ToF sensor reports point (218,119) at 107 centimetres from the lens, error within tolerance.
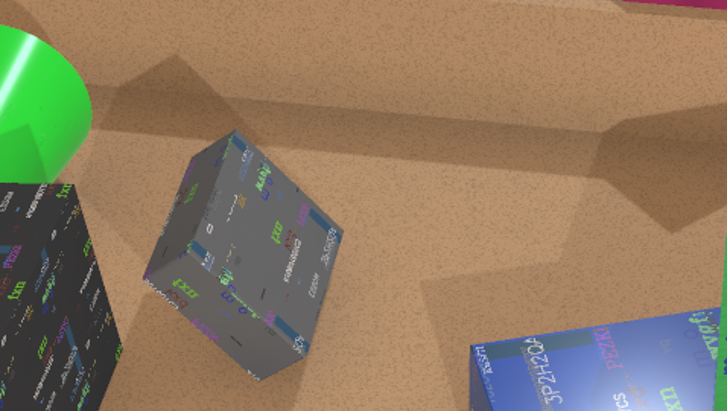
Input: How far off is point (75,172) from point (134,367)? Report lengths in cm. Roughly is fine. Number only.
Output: 16
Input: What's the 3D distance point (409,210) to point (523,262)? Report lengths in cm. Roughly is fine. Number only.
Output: 7
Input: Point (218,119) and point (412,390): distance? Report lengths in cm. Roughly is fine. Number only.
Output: 24
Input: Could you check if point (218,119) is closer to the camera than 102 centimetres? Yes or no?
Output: No.
